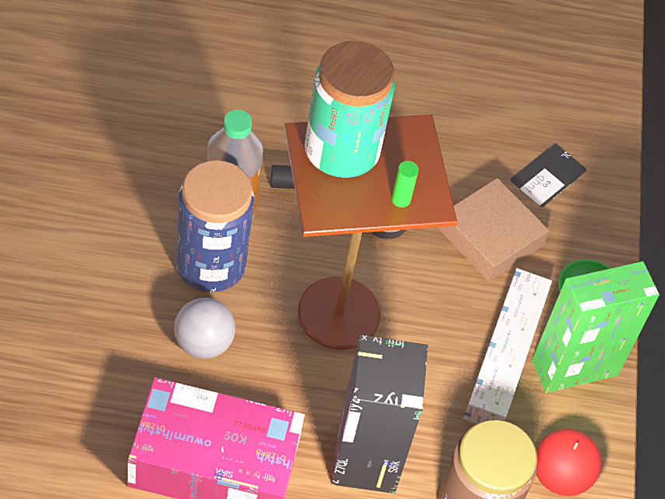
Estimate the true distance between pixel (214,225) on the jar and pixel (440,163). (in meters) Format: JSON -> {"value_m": 0.26}
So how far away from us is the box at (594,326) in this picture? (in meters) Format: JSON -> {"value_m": 1.81}
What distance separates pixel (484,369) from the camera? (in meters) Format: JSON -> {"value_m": 1.88}
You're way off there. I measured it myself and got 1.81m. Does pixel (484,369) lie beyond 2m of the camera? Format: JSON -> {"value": false}
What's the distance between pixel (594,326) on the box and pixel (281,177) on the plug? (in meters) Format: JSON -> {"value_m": 0.41}
